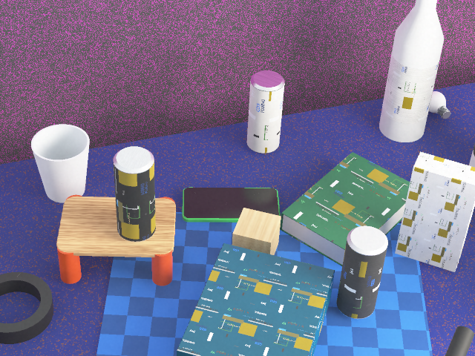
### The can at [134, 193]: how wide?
Probably around 0.05 m.

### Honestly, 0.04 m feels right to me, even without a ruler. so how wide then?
0.05 m

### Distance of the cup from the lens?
It's 1.43 m away.

